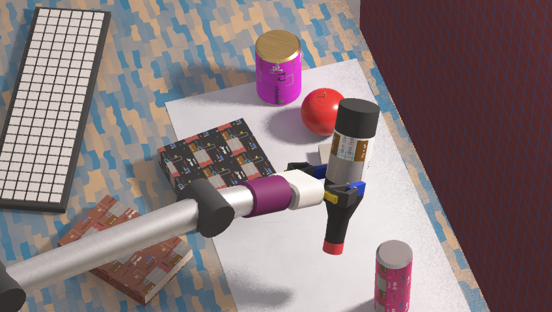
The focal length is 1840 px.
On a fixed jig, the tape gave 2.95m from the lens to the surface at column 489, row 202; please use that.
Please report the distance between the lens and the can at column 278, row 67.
The camera is 2.5m from the can at column 278, row 67.

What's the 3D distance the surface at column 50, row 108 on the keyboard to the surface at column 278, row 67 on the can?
It comes to 0.32m.

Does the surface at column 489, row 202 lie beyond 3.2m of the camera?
No.

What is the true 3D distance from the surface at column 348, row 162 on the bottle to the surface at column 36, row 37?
It comes to 0.61m.

